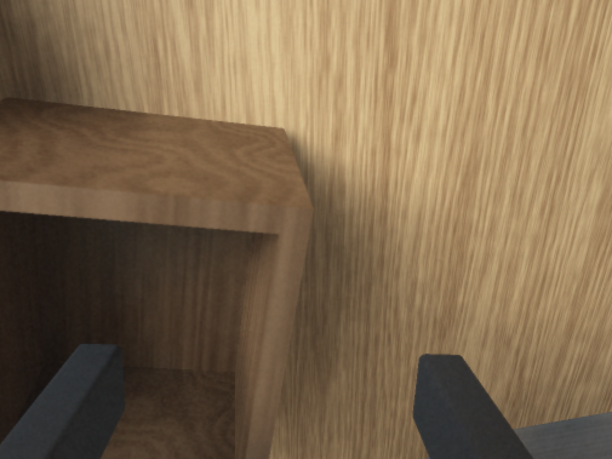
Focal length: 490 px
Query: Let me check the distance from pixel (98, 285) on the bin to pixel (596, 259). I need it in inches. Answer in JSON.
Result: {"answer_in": 7}
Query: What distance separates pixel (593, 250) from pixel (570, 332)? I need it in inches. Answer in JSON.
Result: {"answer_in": 1.5}
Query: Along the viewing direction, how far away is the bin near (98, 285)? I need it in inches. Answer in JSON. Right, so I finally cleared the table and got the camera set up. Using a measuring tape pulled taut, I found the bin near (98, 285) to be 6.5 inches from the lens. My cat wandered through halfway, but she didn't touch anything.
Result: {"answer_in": 6.5}
